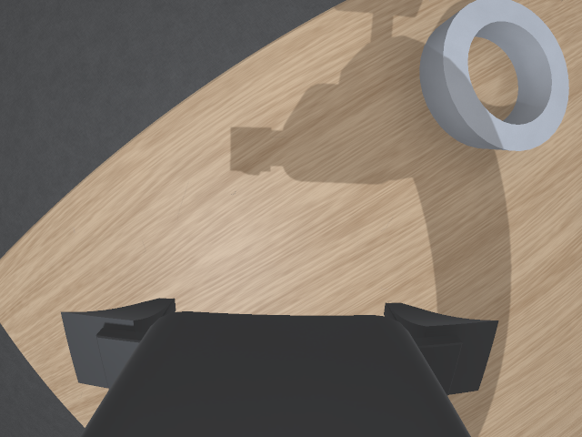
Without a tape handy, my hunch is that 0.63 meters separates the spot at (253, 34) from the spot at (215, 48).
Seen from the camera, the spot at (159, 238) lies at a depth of 0.29 meters.
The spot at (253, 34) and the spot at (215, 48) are 0.13 meters apart.
